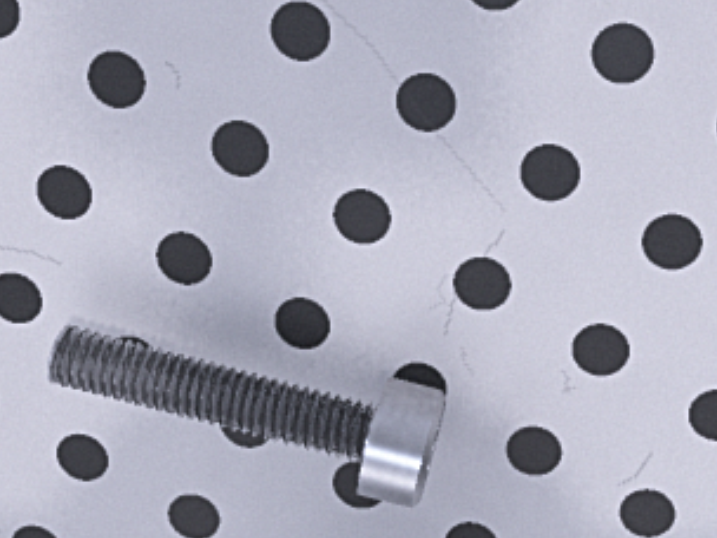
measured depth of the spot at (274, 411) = 17.6 cm
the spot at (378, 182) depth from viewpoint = 17.3 cm
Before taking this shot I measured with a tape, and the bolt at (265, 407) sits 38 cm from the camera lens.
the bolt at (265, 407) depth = 38 cm
